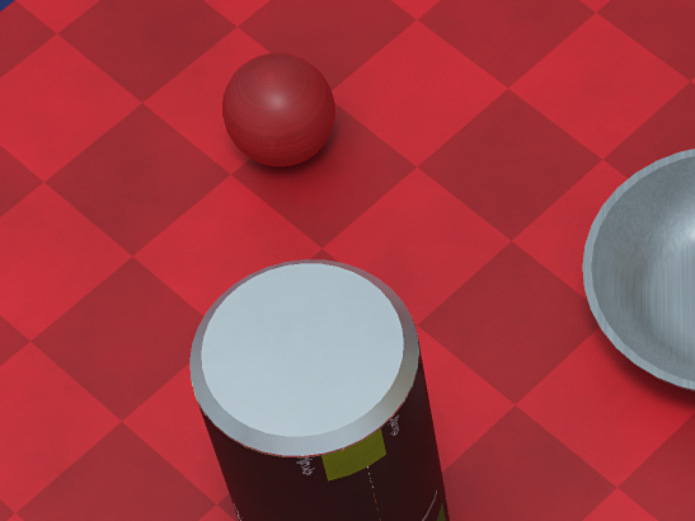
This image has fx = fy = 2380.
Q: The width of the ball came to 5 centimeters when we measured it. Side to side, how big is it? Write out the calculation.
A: True size ~ 5.0 cm (as stated)
So the width is 5.0 cm.
